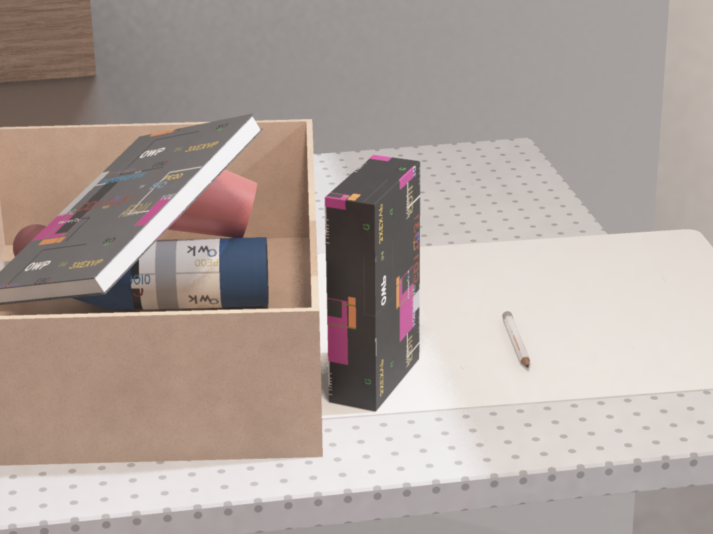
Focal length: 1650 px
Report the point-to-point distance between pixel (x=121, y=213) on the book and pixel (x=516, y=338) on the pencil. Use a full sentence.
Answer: Measured point to point, pixel (x=121, y=213) on the book and pixel (x=516, y=338) on the pencil are 0.339 m apart.
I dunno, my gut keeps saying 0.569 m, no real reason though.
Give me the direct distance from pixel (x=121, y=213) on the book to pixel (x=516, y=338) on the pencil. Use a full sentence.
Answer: Measured point to point, pixel (x=121, y=213) on the book and pixel (x=516, y=338) on the pencil are 0.339 m apart.
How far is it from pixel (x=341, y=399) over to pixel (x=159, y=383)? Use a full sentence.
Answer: The distance from pixel (x=341, y=399) to pixel (x=159, y=383) is 0.162 m.
